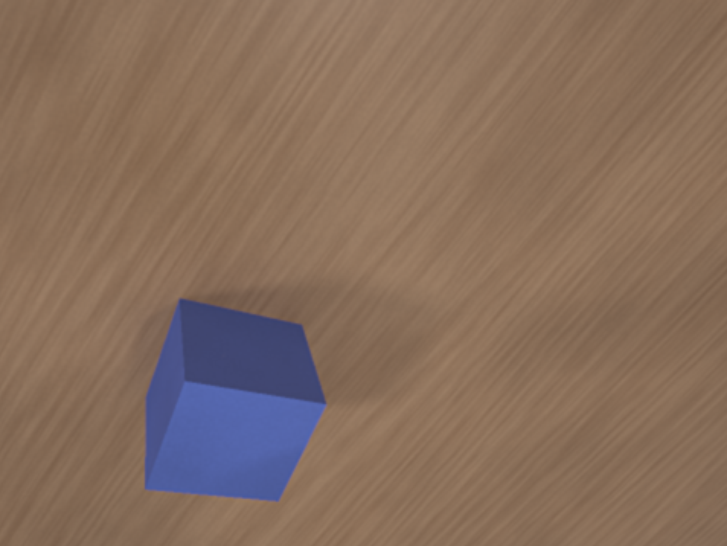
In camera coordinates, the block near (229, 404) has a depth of 0.142 m.
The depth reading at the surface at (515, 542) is 0.25 m.
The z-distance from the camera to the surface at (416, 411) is 0.201 m.
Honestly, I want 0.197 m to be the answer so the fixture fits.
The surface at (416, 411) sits 0.201 m from the camera.
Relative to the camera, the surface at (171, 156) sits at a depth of 0.145 m.
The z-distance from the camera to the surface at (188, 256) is 0.158 m.
